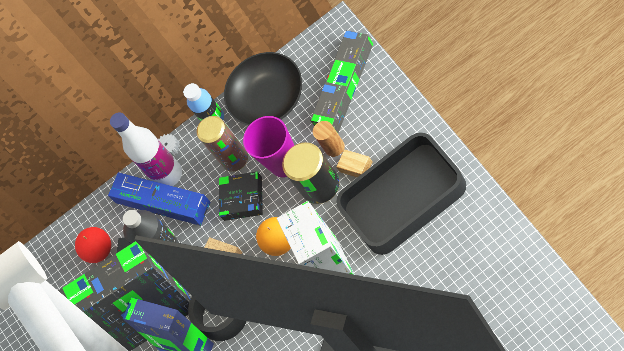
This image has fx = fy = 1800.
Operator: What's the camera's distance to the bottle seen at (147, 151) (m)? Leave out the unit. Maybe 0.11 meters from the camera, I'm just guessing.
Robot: 3.21
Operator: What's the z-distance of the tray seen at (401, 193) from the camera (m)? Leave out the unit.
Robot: 3.18
